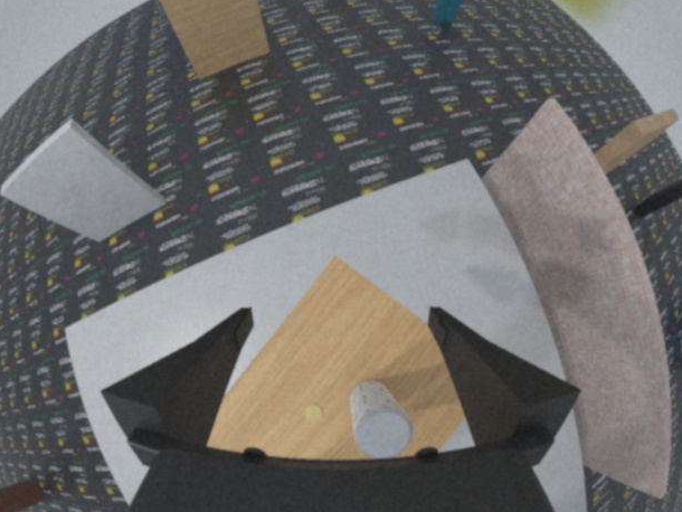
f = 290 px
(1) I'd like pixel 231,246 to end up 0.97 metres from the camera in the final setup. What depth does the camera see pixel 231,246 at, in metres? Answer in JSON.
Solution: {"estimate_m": 1.307}
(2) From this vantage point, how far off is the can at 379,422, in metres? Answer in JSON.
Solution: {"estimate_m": 0.221}
